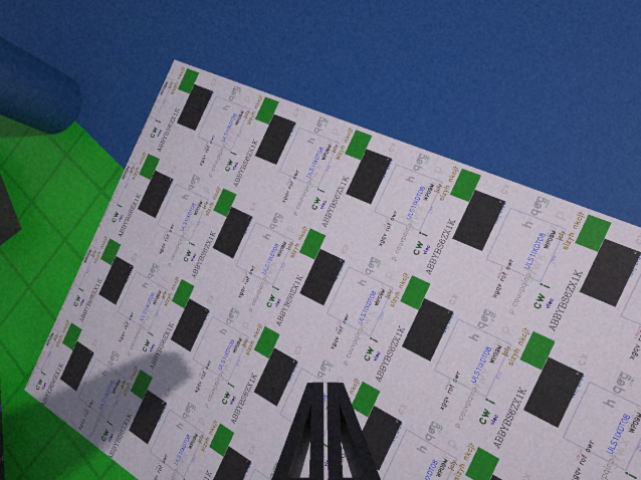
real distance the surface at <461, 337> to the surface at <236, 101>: 16 cm.
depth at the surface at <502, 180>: 16 cm.
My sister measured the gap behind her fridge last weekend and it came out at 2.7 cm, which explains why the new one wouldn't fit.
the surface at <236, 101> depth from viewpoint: 19 cm.
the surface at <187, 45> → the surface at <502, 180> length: 18 cm.
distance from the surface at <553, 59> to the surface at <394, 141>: 8 cm.
